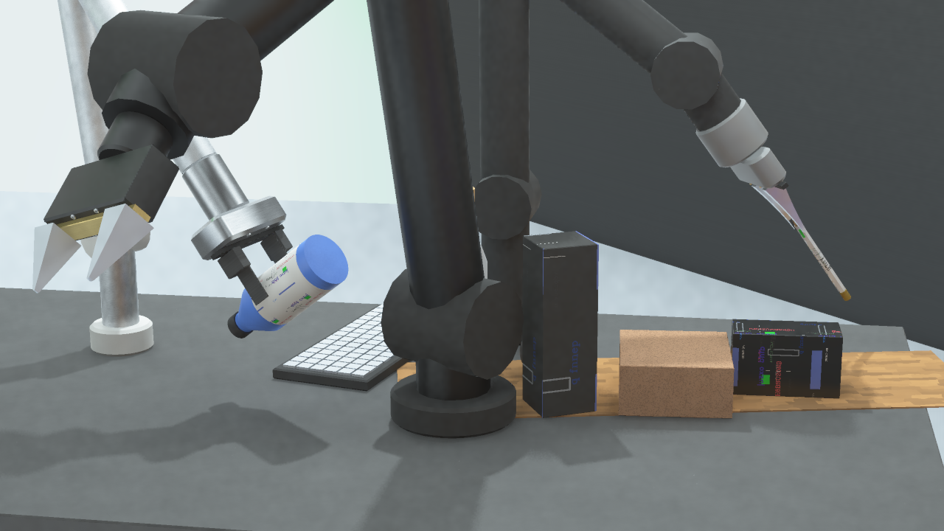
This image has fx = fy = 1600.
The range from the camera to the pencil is 2.04 metres.
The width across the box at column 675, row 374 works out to 0.13 metres.
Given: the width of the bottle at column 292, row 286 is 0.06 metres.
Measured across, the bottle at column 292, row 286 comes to 0.06 metres.
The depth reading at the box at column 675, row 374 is 1.75 metres.
